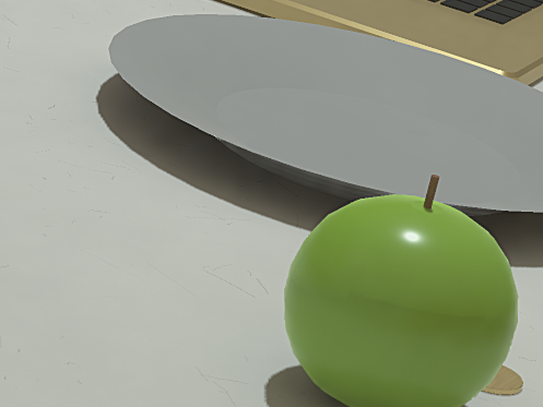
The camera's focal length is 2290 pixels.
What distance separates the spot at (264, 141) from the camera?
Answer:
919 mm
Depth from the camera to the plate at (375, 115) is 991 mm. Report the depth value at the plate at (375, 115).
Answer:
991 mm
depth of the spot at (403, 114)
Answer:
1003 mm
